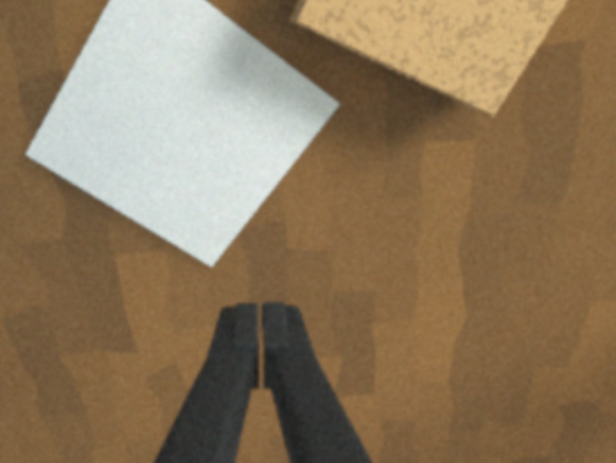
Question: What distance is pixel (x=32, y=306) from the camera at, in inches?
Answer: 9 inches

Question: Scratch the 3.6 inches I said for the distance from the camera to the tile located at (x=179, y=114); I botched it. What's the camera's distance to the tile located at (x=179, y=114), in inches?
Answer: 7.4 inches

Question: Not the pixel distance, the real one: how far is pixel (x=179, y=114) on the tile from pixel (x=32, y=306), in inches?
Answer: 5.4 inches

